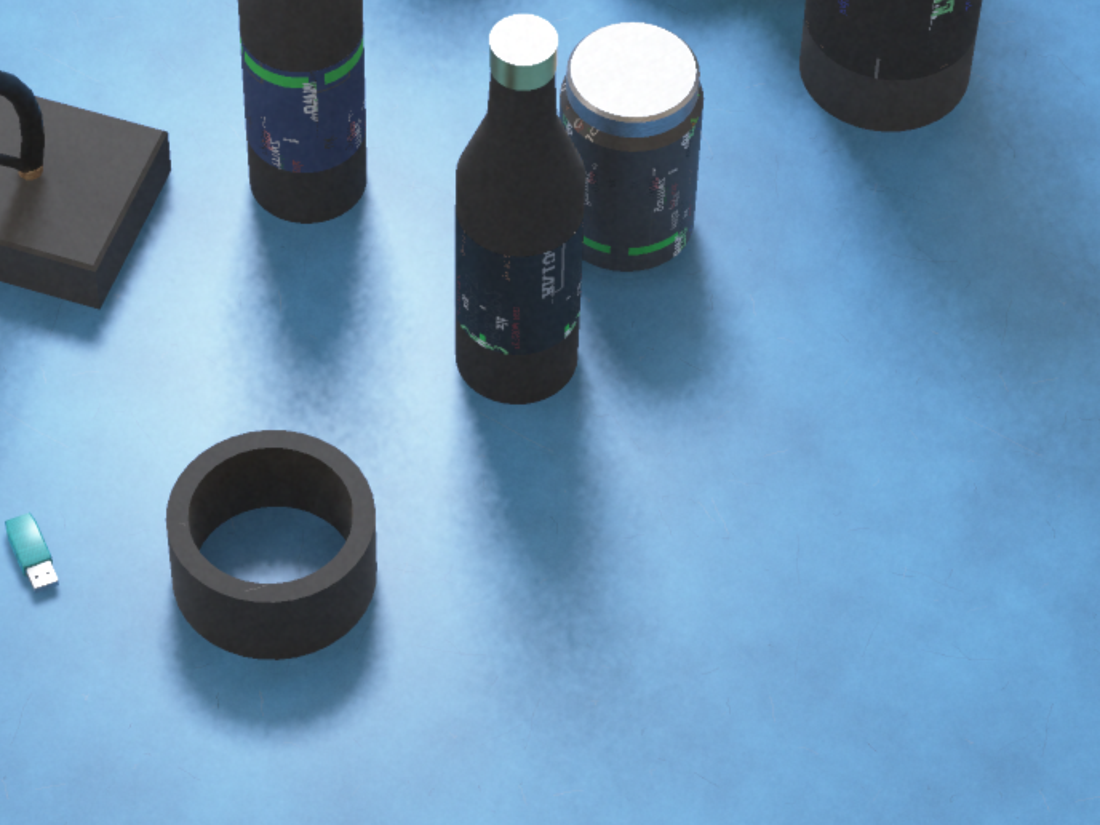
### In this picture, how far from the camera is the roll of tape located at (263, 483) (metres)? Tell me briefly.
Maybe 1.82 meters.

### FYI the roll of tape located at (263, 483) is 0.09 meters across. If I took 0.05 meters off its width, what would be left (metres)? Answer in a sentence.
That comes to 0.04 meters.

